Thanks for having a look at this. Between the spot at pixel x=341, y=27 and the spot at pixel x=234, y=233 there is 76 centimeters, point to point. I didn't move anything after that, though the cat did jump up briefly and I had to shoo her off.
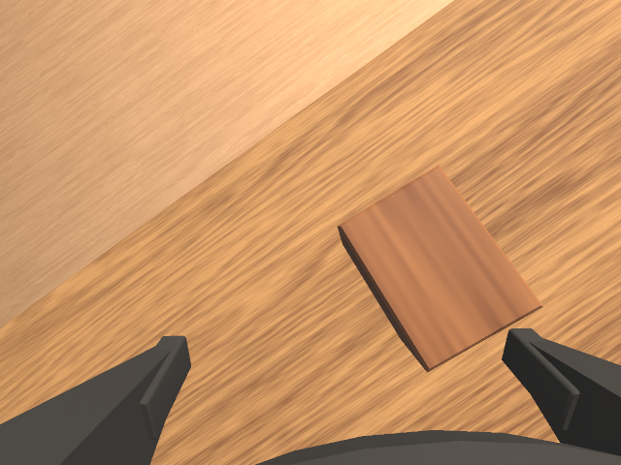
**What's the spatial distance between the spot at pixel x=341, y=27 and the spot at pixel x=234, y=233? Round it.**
76 centimeters.

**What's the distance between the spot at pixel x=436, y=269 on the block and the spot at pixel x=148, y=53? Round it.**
Approximately 95 centimeters.

